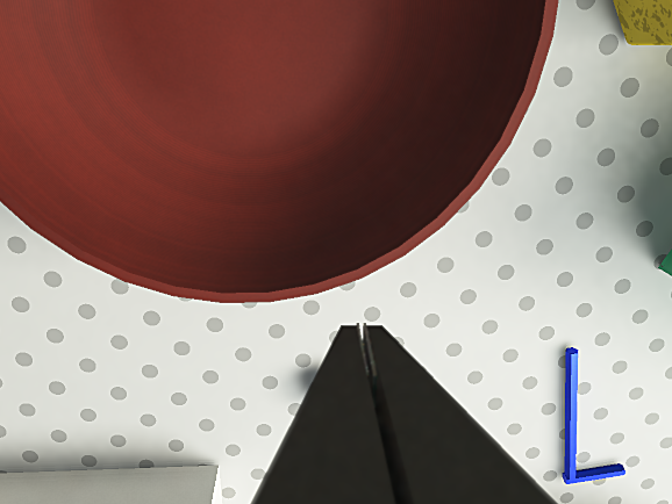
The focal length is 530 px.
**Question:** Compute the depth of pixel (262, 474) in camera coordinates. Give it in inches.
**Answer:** 8.3 in

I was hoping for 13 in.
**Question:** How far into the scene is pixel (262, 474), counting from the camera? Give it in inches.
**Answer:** 8.3 in

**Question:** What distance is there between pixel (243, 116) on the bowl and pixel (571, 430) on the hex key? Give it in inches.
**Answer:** 6.6 in

